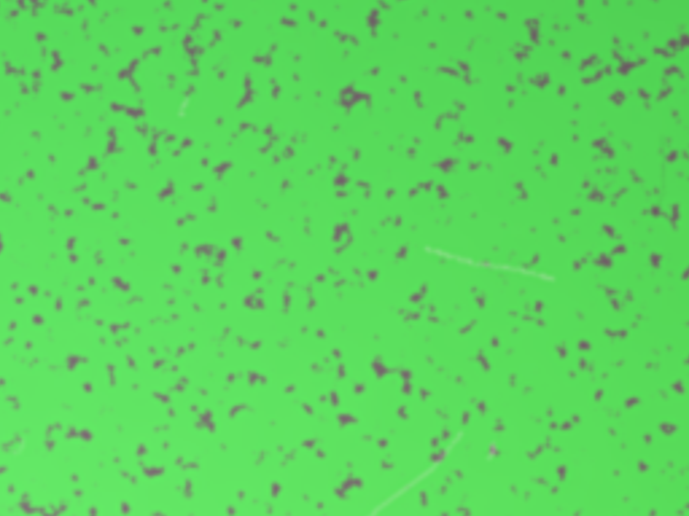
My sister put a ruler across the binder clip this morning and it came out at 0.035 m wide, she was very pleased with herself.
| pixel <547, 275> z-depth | 0.323 m. |
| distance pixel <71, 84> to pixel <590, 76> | 0.129 m. |
